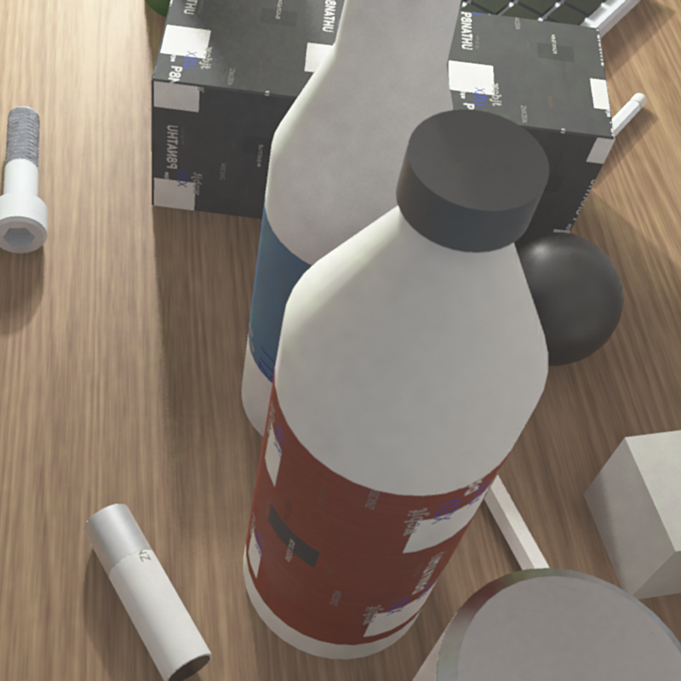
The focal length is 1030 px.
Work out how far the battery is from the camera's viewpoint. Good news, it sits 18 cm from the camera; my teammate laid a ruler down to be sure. 18 cm
